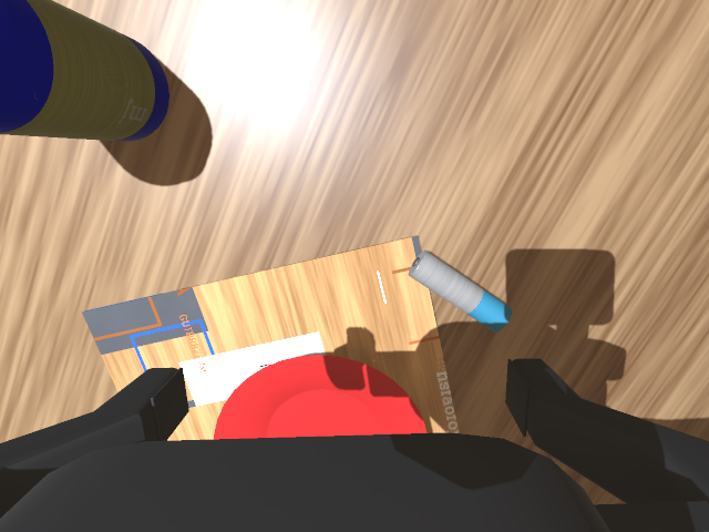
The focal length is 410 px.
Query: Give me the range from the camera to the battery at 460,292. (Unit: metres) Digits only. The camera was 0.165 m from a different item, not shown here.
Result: 0.234
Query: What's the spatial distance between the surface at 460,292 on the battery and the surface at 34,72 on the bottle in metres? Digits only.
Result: 0.207
